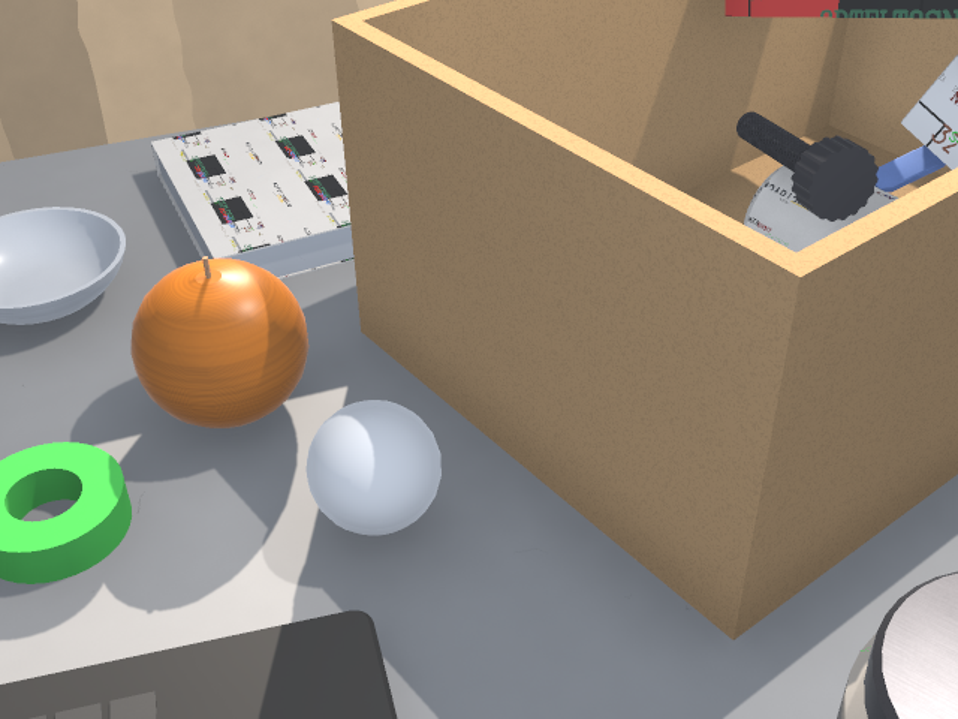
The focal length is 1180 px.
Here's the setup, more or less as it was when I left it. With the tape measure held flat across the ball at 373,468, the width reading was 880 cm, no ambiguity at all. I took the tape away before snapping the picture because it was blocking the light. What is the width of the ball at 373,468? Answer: That 880 cm doesn't fit this picture. I'd estimate 5.5 cm.
